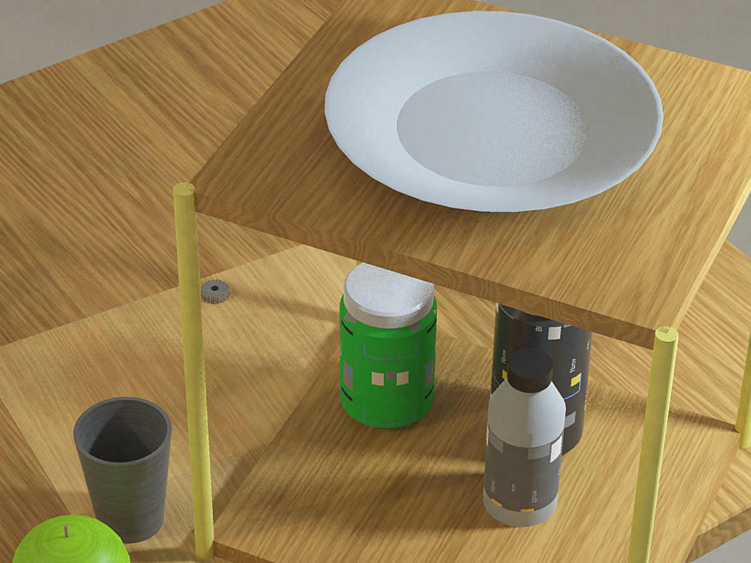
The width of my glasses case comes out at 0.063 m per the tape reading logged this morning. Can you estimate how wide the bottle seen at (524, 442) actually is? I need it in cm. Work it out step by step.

Distance from the camera ≈ 151.3 cm
Endpoints: (487, 435), (562, 440)
Apparent size = √((562 − 487)² + (440 − 435)²) = 75 px
Focal length ≈ 2230 px
Physical size = distance from the camera × apparent size / focal length = 151.3 × 75 / 2230 = 5.1 cm
